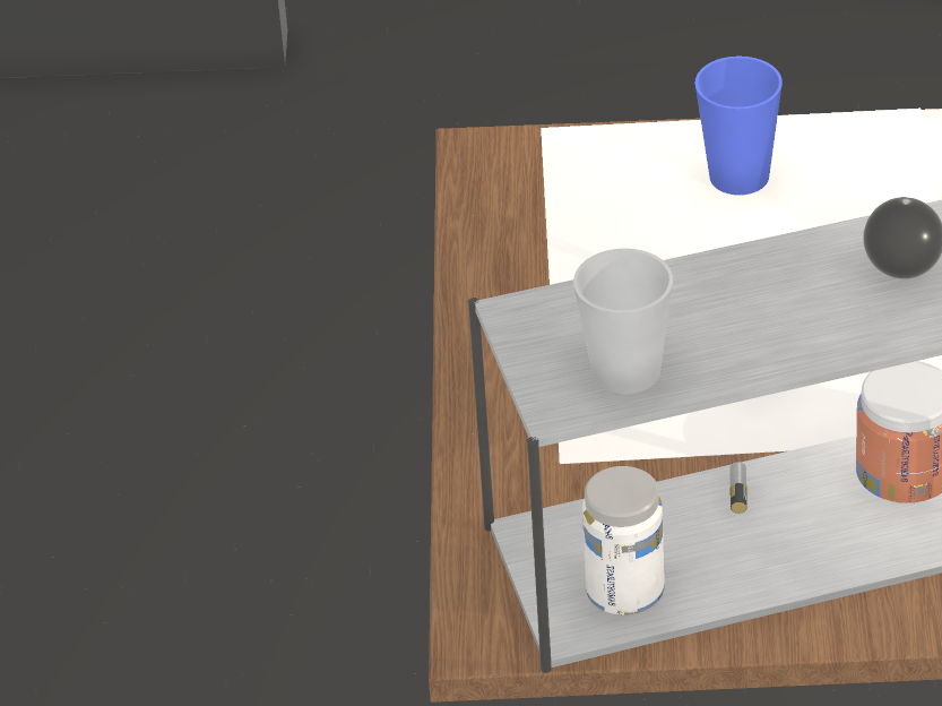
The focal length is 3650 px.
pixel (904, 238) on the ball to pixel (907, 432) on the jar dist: 0.22 metres
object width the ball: 0.06 metres
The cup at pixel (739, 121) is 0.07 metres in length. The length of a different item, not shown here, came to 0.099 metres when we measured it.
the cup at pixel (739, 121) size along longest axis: 0.07 metres
